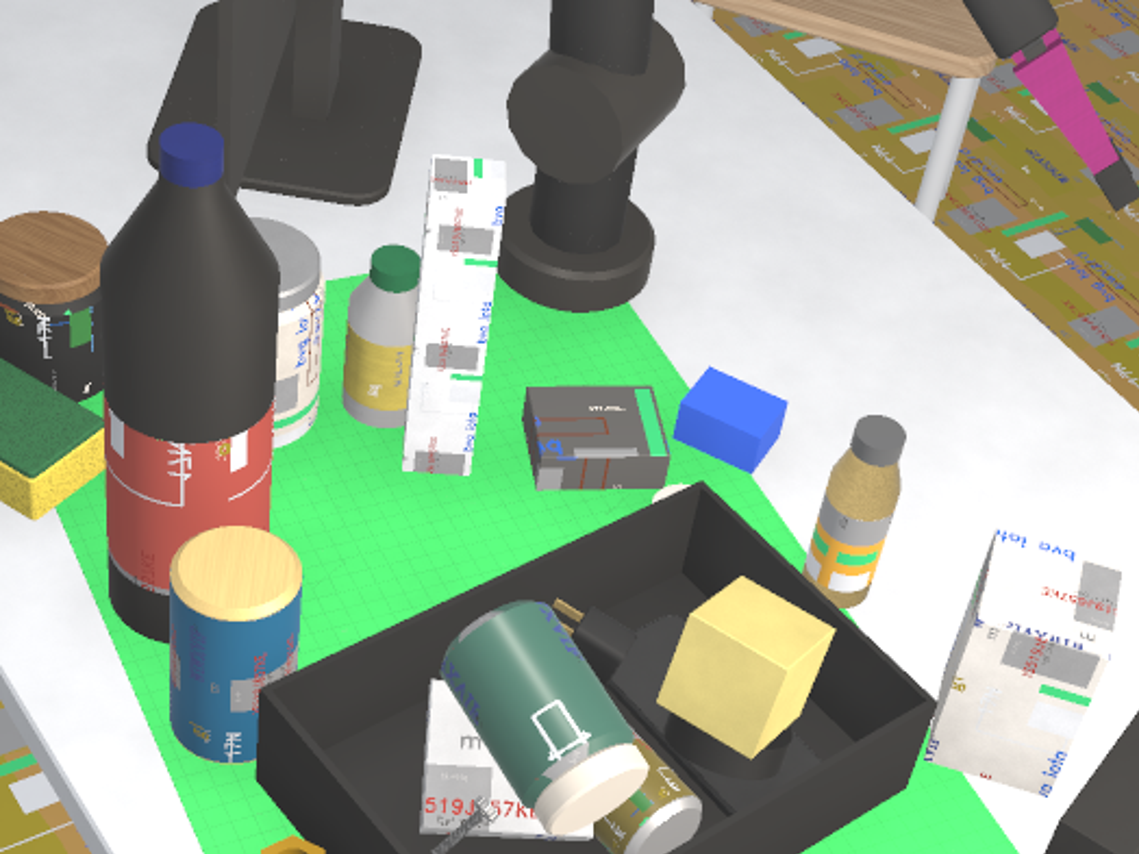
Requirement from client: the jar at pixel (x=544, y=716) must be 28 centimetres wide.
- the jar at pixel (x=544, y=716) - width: 6.4 centimetres.
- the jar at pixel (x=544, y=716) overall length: 11.9 centimetres.
